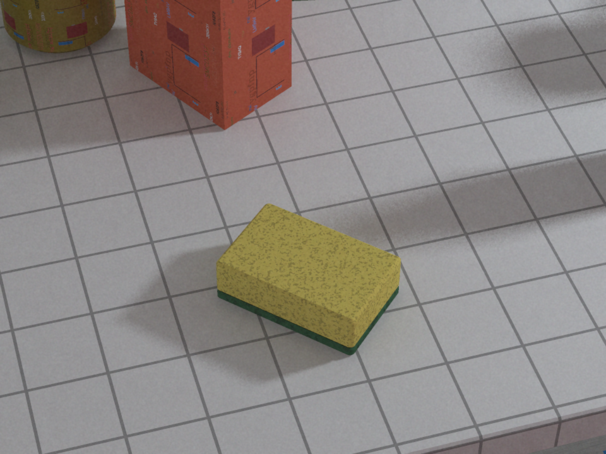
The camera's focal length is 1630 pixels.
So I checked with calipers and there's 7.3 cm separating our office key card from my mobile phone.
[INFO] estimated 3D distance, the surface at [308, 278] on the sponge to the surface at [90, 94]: 24.8 cm
